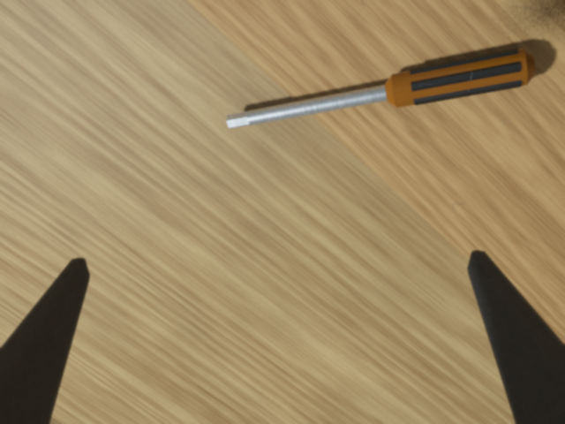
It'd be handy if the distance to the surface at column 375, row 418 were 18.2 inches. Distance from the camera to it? 12.8 inches
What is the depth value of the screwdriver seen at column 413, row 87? 8 inches
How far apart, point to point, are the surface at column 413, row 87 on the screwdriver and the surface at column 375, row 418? 8.3 inches
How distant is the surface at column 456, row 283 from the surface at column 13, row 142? 9.2 inches
